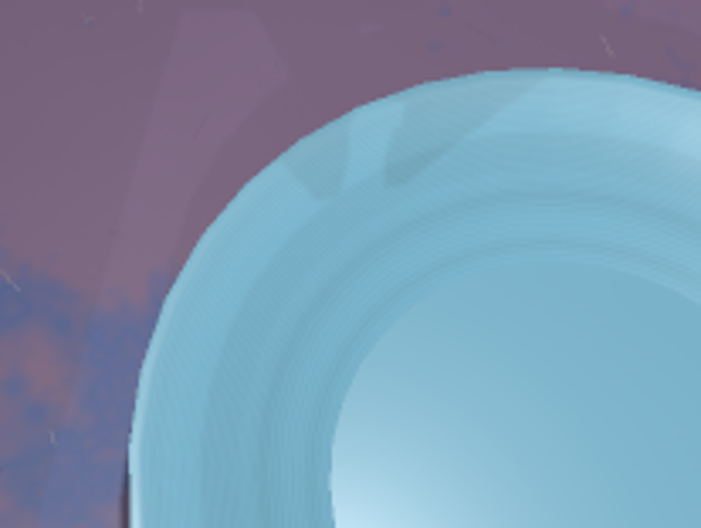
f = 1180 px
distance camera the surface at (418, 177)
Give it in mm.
Around 277 mm.
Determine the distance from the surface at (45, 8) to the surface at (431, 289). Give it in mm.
Just about 129 mm.
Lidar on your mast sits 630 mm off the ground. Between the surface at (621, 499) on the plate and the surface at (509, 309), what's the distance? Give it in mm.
They're about 48 mm apart.
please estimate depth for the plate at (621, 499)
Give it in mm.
258 mm, roughly.
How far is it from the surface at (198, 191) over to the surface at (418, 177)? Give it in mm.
Somewhere around 54 mm.
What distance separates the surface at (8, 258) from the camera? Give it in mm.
About 273 mm from the camera.
